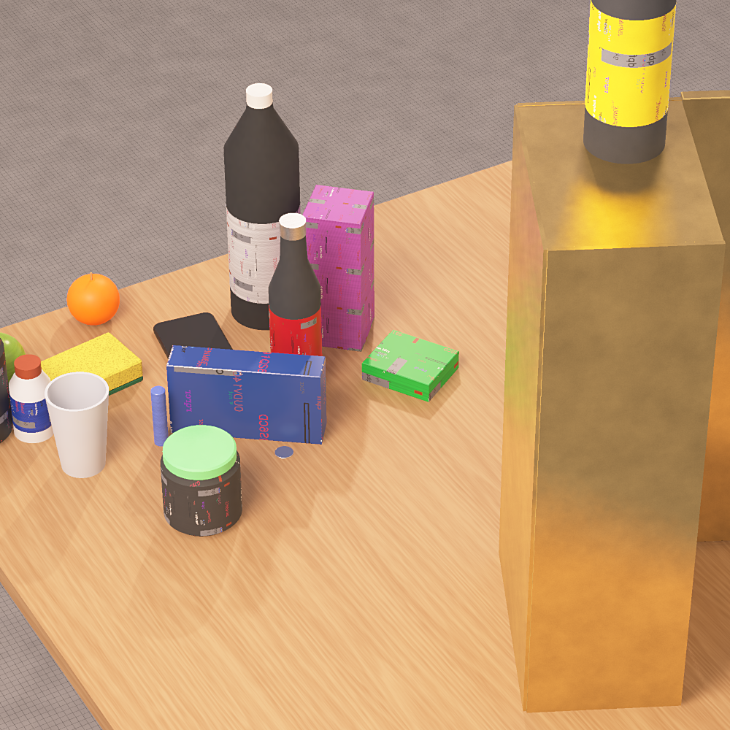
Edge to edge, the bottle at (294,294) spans 0.2 feet.
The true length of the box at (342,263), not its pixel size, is 0.6 feet.
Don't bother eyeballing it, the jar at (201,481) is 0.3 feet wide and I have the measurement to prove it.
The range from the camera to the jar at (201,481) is 9.6 feet.
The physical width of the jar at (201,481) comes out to 0.3 feet.
